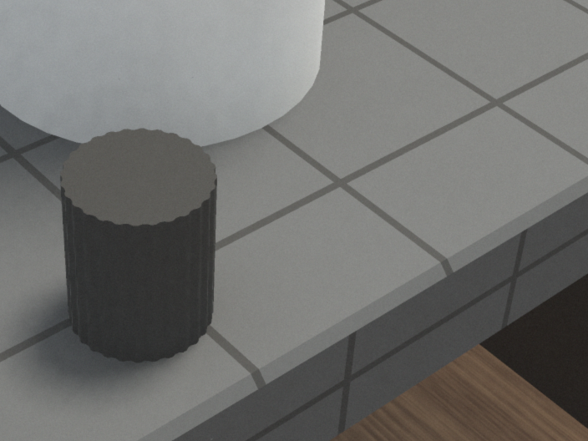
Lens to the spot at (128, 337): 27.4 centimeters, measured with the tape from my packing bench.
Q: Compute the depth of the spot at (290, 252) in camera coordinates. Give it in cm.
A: The distance from the camera to the spot at (290, 252) is 30.5 cm.
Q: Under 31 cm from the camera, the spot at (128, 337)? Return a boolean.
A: True
